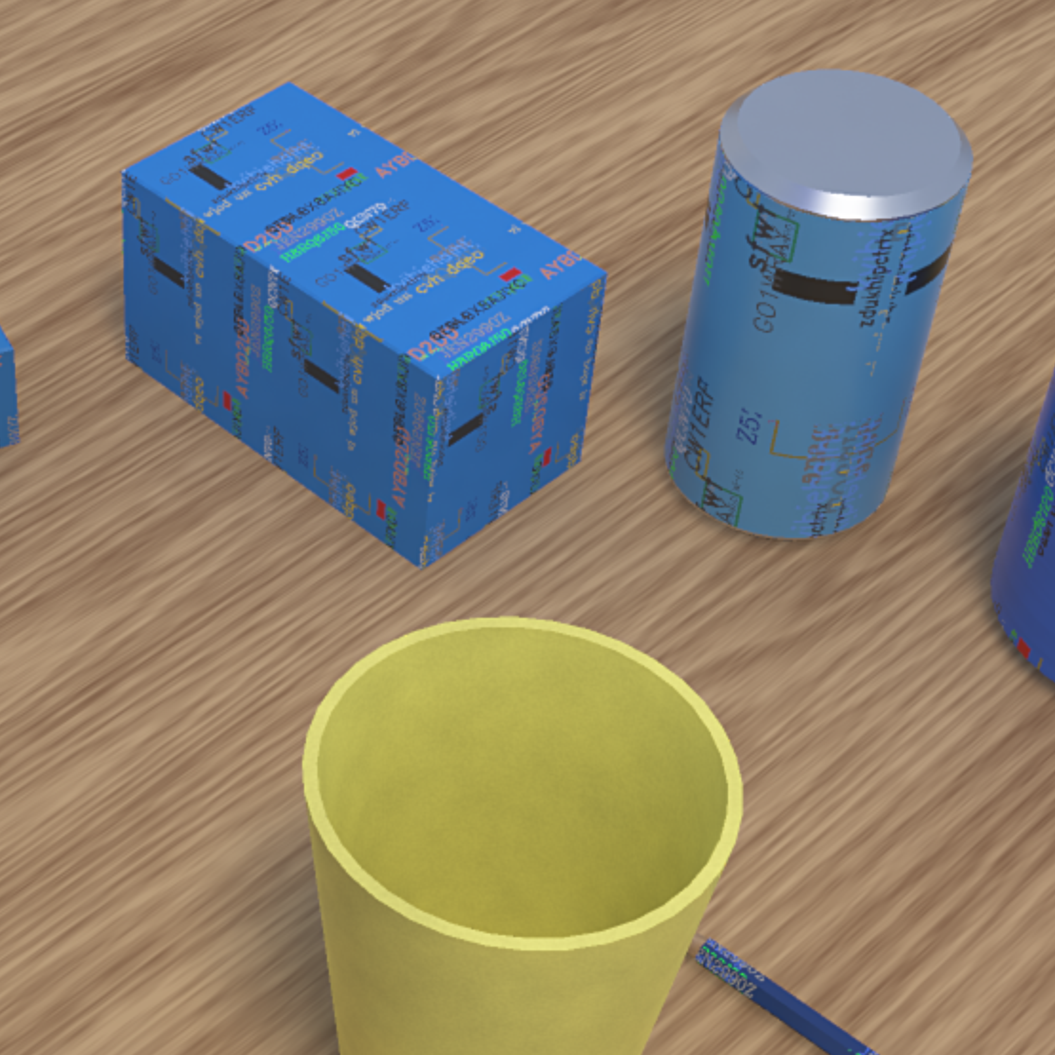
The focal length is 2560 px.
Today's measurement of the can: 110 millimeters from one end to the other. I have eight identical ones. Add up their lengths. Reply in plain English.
That comes to 880 millimeters.
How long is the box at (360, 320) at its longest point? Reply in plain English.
The overall length of the box at (360, 320) works out to 129 millimeters.
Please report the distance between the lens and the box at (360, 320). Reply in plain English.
The z-distance from the camera to the box at (360, 320) is 581 millimeters.
